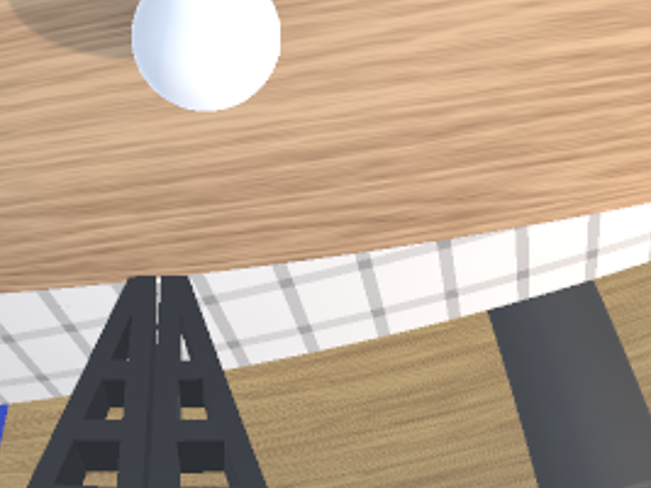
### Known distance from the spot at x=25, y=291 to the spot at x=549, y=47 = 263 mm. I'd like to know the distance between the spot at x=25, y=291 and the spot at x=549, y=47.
263 mm

